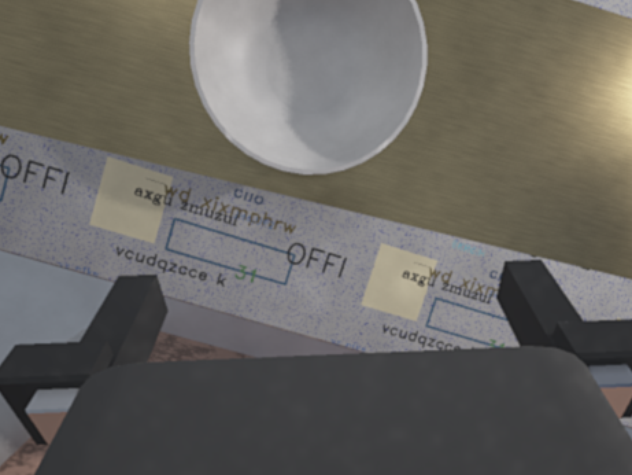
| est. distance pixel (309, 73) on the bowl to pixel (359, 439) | 30.6 cm. |
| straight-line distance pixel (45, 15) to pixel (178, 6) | 9.3 cm. |
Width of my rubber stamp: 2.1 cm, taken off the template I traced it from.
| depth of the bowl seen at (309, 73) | 33.4 cm. |
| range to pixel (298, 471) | 6.7 cm. |
